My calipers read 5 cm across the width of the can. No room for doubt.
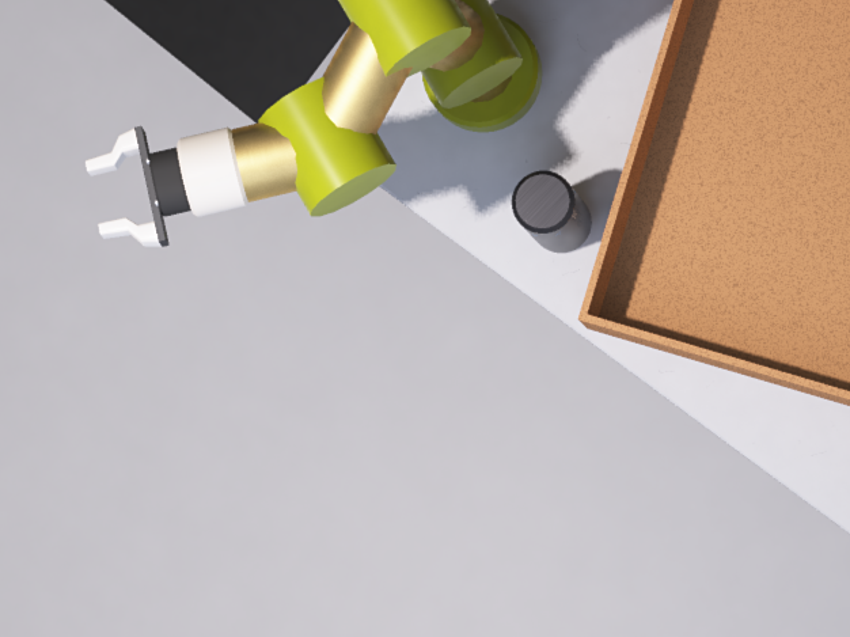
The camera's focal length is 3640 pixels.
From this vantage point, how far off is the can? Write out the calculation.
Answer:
Actual size ≈ 5.0 cm (from the question)
Opposite edges: (529, 233), (574, 189)
Size in pixels = √((574 − 529)² + (233 − 189)²) = 63 px
Distance from the camera = focal length × actual size ÷ size in pixels = 3640 × 5.0 ÷ 63 = 288.9 cm
